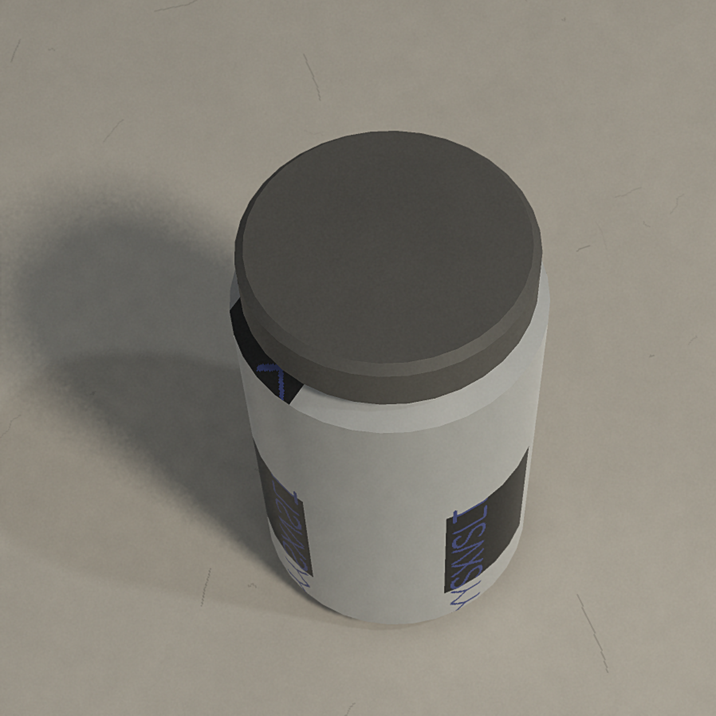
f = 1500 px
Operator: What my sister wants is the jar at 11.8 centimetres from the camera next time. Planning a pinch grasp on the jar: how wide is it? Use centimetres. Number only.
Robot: 7
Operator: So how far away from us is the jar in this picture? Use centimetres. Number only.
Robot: 30.8
